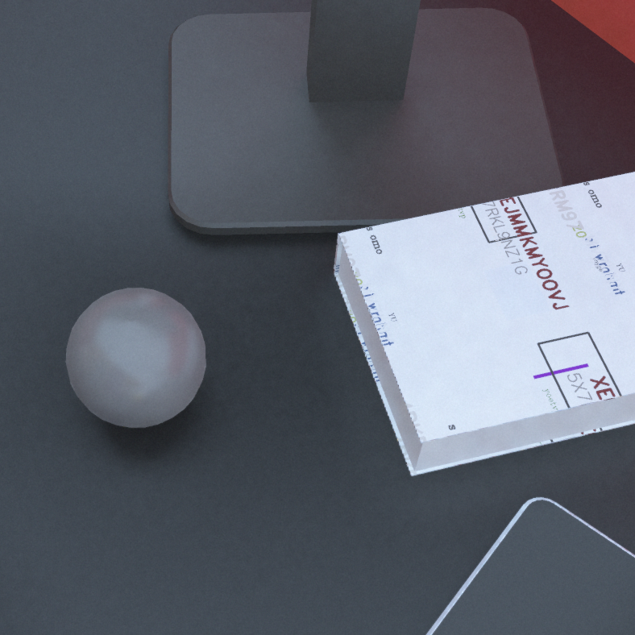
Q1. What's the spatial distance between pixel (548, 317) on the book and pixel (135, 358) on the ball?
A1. 202 millimetres

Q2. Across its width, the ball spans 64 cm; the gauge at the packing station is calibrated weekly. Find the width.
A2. That 64 cm doesn't fit this picture. I'd estimate 64 millimetres.

